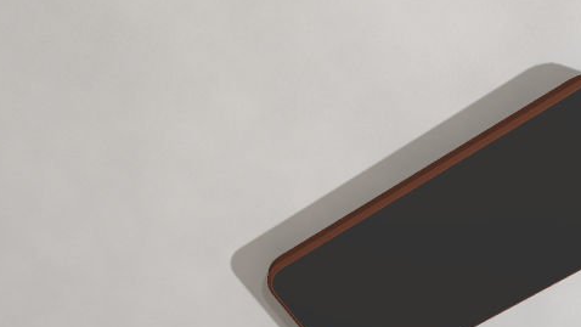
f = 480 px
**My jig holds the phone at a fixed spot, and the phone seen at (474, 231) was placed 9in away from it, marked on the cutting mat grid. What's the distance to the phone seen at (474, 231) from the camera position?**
9in.

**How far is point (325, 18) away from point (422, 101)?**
Roughly 2in.

